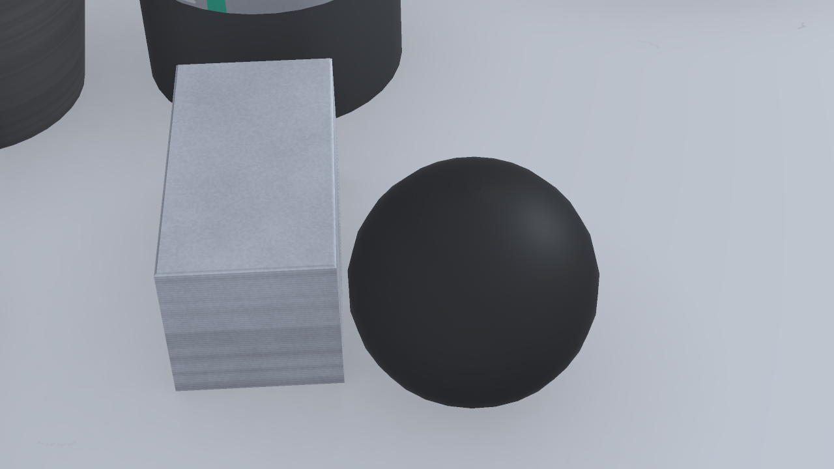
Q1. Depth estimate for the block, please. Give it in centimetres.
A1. ~33 cm

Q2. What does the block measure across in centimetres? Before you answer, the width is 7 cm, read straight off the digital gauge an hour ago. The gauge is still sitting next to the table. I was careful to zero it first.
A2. 7 cm

